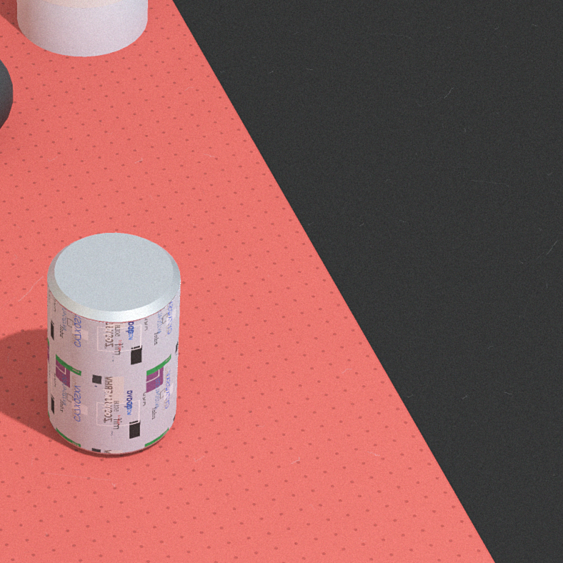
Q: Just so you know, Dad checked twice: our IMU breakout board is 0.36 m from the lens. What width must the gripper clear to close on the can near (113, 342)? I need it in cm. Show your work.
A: Depth ≈ 166.1 cm
Edge pixels: (47, 343), (178, 343)
Size in the image = 178 - 47 = 131 px
Focal length ≈ 2980 px
Physical size = depth × size in the image / focal length = 166.1 × 131 / 2980 = 7.3 cm
